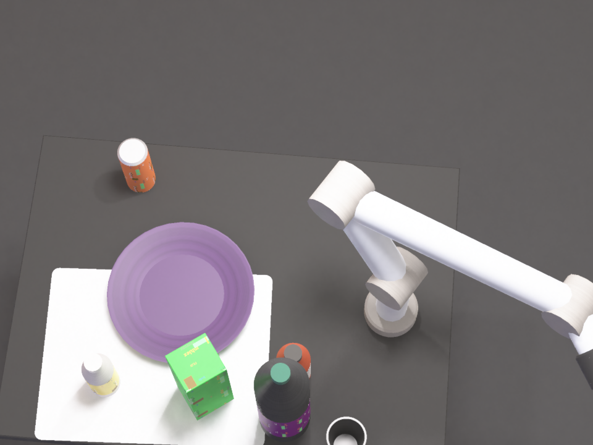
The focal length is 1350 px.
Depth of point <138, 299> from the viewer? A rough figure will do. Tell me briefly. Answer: Looks like 2.4 metres.
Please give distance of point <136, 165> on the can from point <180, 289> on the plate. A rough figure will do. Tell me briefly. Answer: Straight line: 0.2 metres.
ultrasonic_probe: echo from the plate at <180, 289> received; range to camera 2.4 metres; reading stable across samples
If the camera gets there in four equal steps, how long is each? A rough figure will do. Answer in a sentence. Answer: That would be 0.6 metres.
